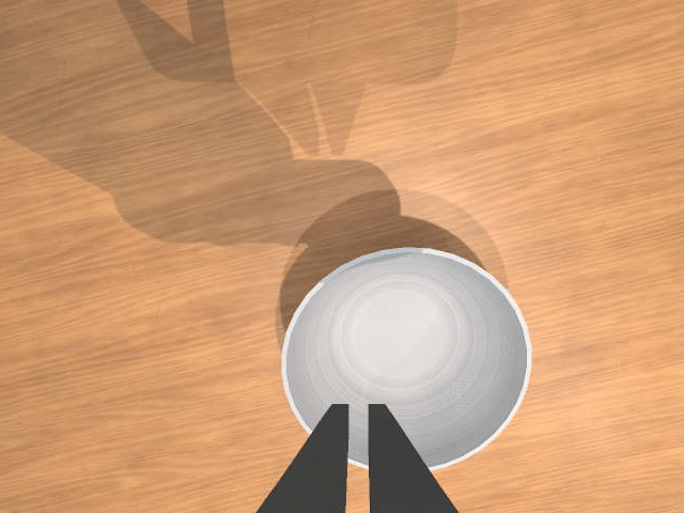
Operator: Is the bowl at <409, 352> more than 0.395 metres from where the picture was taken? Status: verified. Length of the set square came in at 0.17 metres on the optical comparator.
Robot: No.
